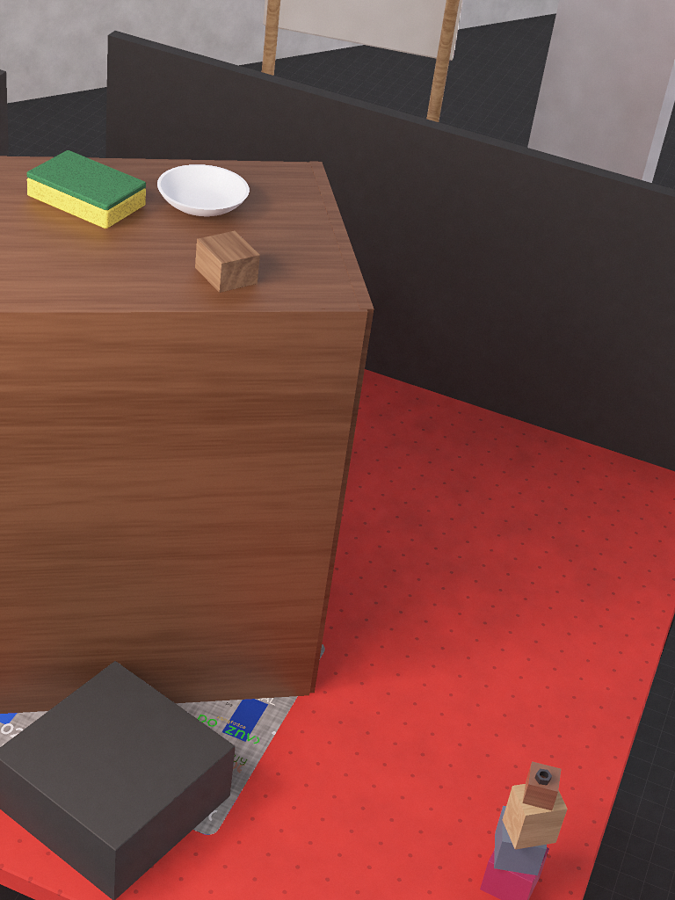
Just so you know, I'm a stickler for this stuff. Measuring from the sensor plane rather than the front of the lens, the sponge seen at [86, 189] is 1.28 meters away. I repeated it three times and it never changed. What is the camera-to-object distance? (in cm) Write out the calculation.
Depth = 128.0 cm (as stated)
Answer: 128.0 cm
